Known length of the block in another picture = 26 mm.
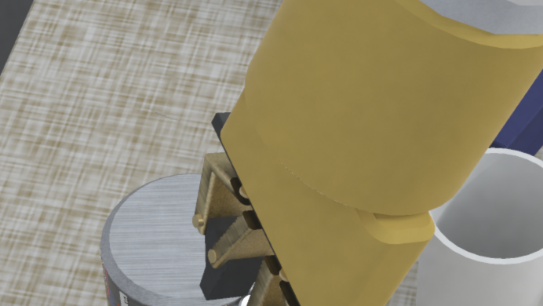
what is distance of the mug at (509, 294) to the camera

approx. 827 mm

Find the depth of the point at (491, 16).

approx. 500 mm

